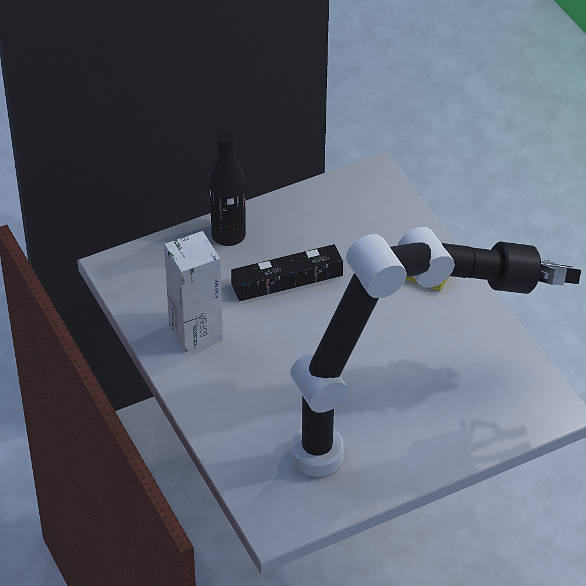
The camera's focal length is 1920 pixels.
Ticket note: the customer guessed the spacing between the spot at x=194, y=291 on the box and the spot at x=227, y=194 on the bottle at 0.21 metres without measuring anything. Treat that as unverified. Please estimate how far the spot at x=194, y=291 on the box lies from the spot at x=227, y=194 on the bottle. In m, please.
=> Approximately 0.24 metres.
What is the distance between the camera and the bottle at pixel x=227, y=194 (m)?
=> Approximately 3.25 metres.
